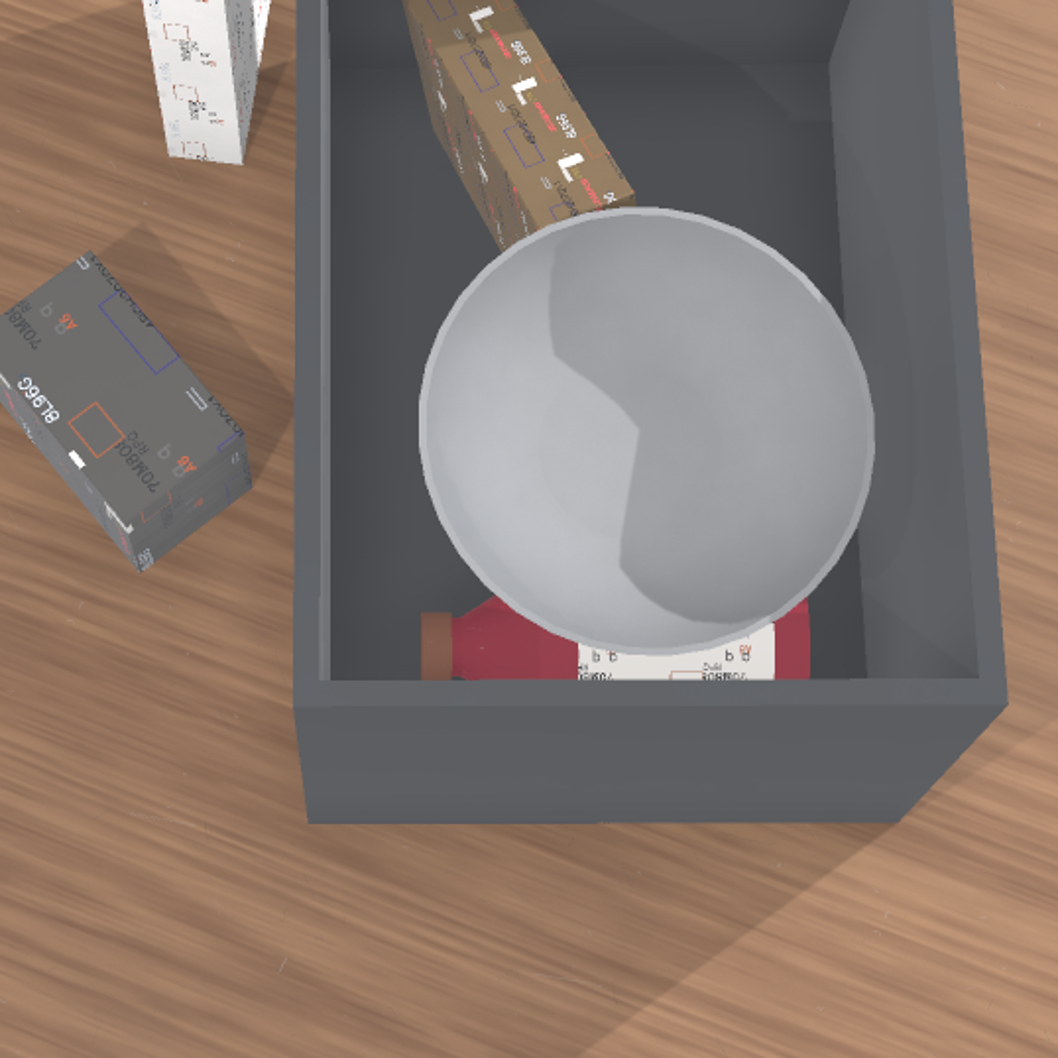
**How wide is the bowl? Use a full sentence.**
The bowl has a width of 0.177 m.

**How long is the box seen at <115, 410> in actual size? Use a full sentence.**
The overall length of the box seen at <115, 410> works out to 0.128 m.

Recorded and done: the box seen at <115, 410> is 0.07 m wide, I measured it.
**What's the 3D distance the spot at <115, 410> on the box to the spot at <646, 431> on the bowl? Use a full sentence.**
The distance from the spot at <115, 410> on the box to the spot at <646, 431> on the bowl is 0.218 m.

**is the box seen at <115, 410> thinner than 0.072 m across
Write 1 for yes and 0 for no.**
1

